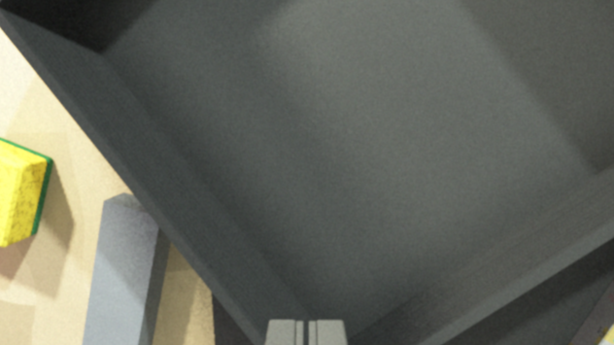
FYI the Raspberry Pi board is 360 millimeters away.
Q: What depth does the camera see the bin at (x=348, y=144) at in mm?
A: 313 millimeters
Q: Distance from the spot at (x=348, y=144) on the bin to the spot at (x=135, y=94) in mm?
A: 135 millimeters
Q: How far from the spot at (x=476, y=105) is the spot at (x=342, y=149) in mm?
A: 78 millimeters
